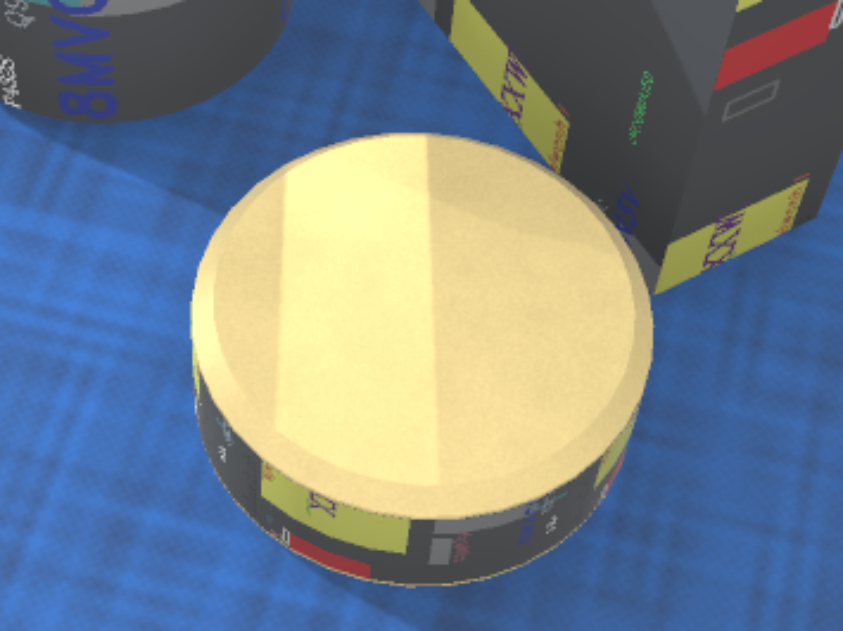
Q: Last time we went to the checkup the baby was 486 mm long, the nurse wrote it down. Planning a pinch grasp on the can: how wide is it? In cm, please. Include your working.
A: Distance from the camera ≈ 36.6 cm
Edge pixels: (193, 359), (651, 359)
Size in the image = 651 - 193 = 458 px
Focal length ≈ 2030 px
Actual size = distance from the camera × size in the image / focal length = 36.6 × 458 / 2030 = 8.3 cm
